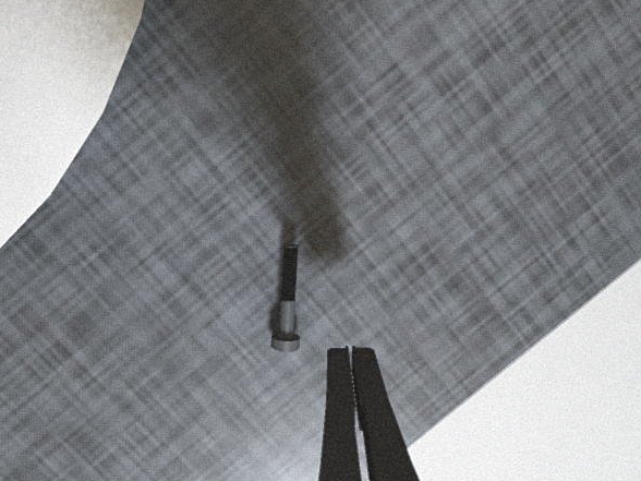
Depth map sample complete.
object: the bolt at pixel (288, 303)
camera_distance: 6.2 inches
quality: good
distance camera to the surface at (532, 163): 6.6 inches
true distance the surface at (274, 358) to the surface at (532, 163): 4 inches
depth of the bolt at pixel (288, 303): 6.2 inches
